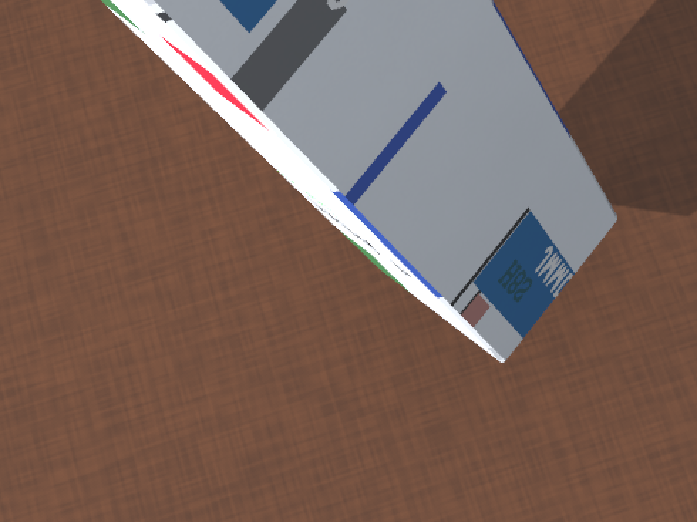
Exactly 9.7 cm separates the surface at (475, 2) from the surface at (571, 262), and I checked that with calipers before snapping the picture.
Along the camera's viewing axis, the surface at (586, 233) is 32.4 cm out.
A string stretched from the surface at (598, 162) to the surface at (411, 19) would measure 14.8 cm.
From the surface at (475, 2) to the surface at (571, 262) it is 9.7 cm.
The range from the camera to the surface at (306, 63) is 22.1 cm.
